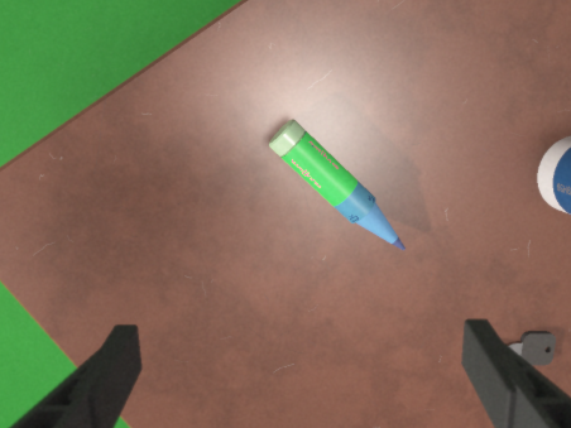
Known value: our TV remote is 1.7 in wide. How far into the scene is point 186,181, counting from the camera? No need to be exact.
11 in

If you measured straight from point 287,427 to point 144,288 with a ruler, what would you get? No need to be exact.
4 in

